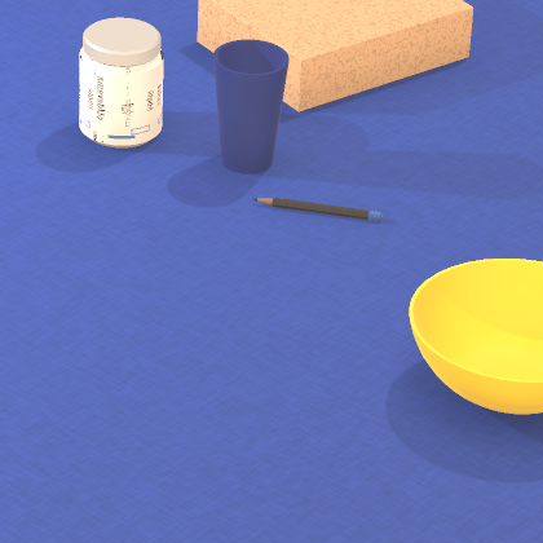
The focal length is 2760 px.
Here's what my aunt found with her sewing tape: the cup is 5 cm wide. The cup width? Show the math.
True size ≈ 5.0 cm (your figure)
Answer: 5.0 cm
